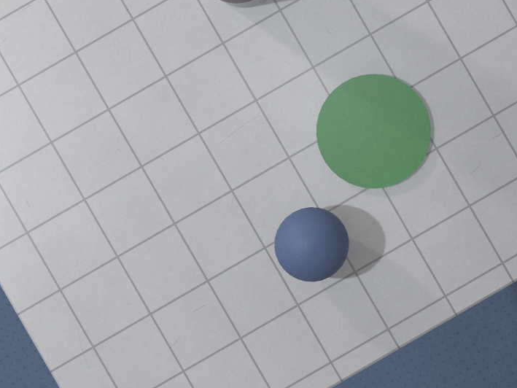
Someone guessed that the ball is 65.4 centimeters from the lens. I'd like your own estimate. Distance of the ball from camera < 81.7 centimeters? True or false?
false
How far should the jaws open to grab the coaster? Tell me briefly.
Maybe 8.9 centimeters.
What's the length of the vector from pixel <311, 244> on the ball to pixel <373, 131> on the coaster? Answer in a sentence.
They're about 10.8 centimeters apart.
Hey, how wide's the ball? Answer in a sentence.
It's about 5.6 centimeters across.
